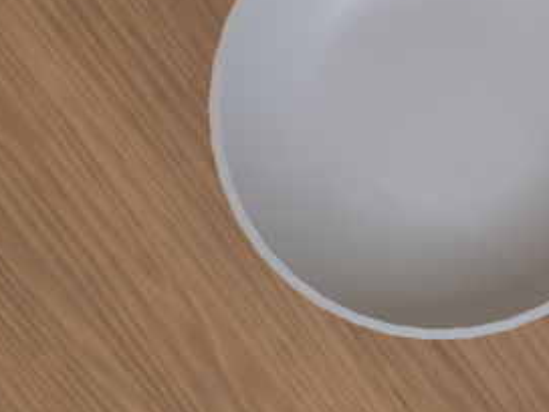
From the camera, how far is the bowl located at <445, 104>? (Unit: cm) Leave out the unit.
25.3
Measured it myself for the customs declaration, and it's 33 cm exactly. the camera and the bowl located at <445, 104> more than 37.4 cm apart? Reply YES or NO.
NO.
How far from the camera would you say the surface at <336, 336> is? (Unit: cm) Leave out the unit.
35.3
